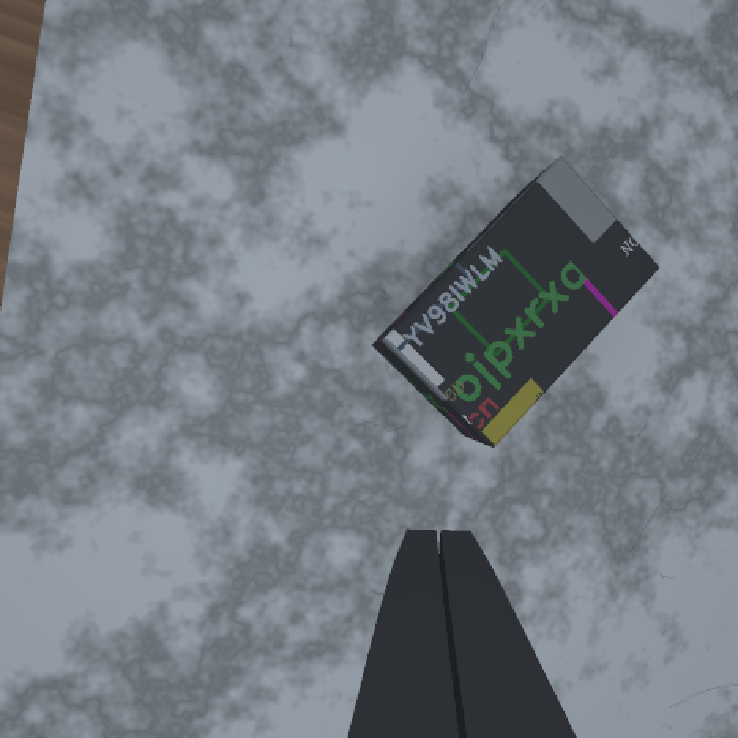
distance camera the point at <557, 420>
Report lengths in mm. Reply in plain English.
176 mm, roughly.

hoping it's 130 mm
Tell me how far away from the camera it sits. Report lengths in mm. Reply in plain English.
Maybe 176 mm.

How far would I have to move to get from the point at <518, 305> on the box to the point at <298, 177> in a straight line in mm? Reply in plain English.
The distance is about 79 mm.

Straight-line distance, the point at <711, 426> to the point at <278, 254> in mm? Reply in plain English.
Around 161 mm, point to point.

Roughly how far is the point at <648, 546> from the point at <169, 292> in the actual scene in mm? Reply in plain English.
Around 180 mm, point to point.

